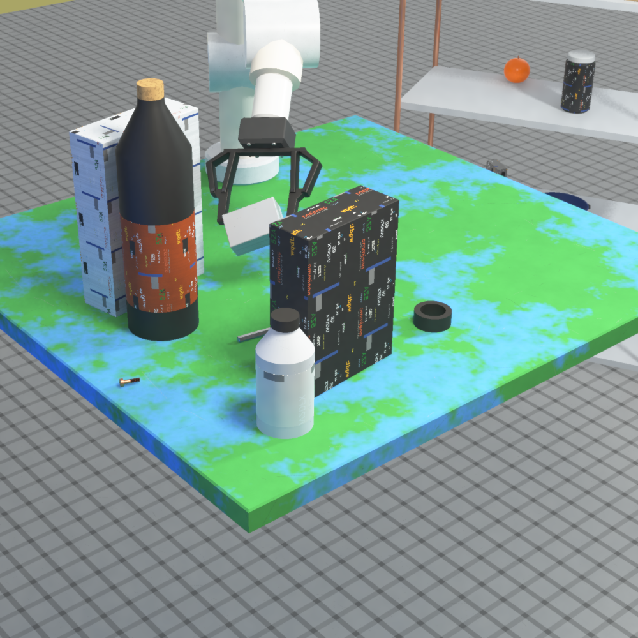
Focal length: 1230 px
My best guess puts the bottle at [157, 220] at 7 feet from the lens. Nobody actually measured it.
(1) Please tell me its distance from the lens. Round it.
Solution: approx. 5 feet
